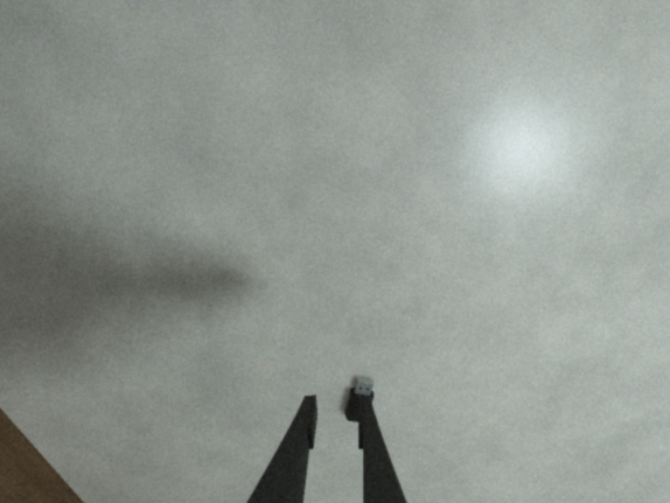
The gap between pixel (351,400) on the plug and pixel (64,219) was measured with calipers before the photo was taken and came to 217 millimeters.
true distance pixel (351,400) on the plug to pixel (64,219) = 217 millimeters
